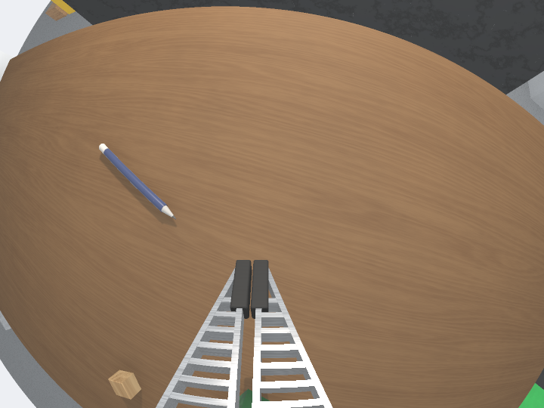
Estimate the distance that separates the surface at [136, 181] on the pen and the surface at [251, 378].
Straight line: 21.8 centimetres.

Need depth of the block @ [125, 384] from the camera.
18.1 centimetres or so.

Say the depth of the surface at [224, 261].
I'd estimate 19.2 centimetres.

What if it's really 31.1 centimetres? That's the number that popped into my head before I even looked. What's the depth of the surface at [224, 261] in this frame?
The depth is 19.2 centimetres.

